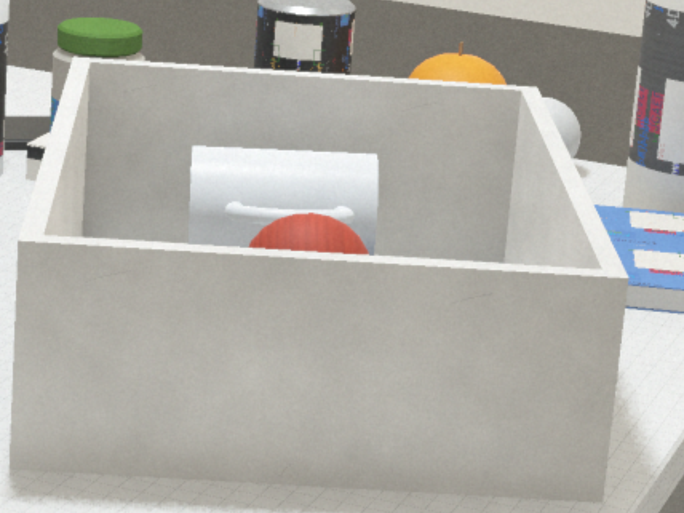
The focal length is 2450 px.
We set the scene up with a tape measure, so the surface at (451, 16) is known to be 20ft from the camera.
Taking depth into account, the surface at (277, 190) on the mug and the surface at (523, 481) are 1ft apart.
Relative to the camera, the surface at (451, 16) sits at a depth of 20ft.
